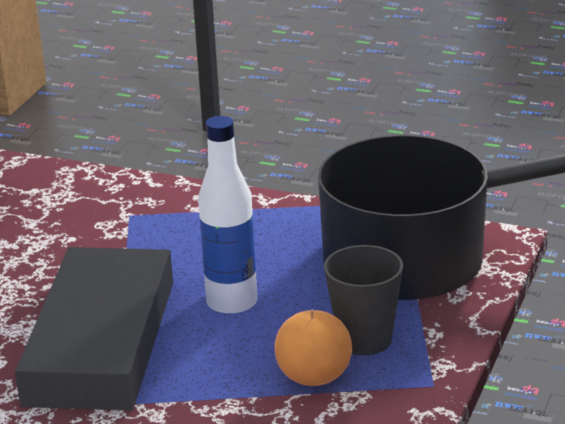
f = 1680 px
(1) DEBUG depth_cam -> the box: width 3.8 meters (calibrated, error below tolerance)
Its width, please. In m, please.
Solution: About 0.13 meters, going by the photo. Is 3.8 meters a typo?
